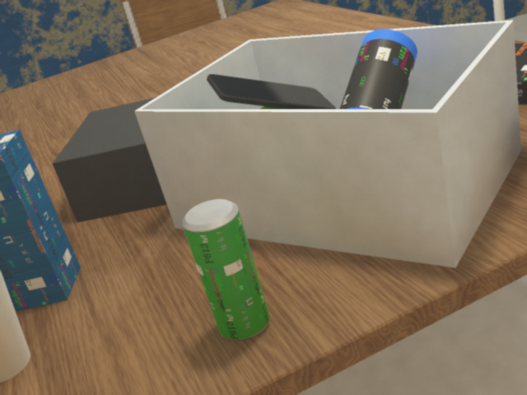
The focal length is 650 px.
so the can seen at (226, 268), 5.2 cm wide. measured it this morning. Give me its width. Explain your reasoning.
True size = 5.2 cm (given)
There's nothing to calculate: the width is 5.2 cm.
